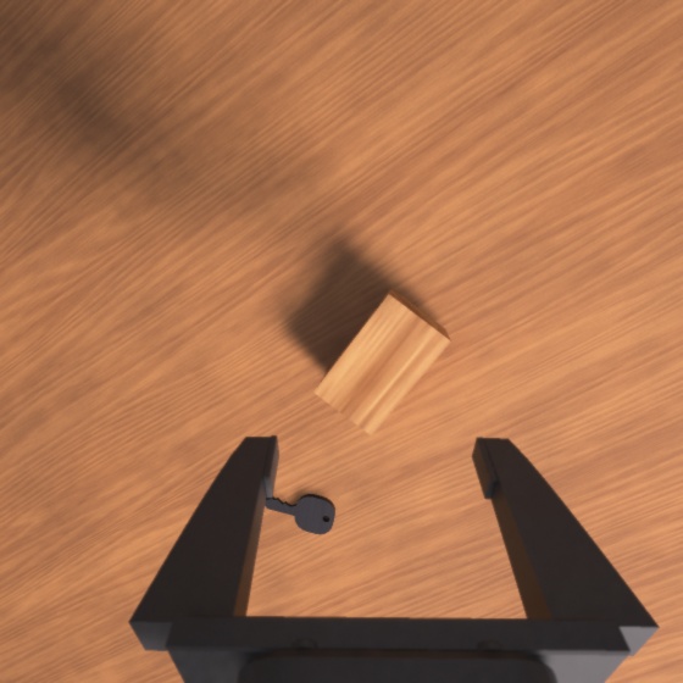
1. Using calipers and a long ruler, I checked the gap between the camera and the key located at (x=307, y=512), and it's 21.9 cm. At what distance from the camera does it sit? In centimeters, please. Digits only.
21.9
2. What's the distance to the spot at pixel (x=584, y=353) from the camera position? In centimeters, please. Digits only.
18.5
